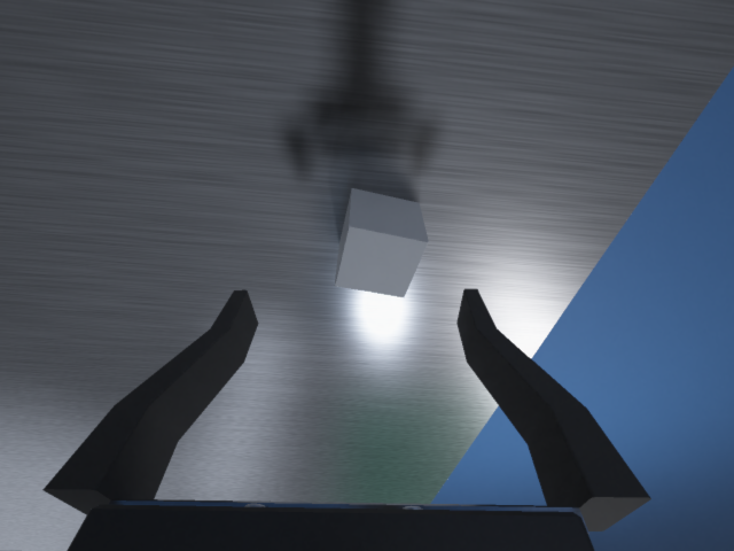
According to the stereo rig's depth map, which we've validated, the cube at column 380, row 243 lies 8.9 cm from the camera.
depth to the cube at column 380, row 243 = 8.9 cm.
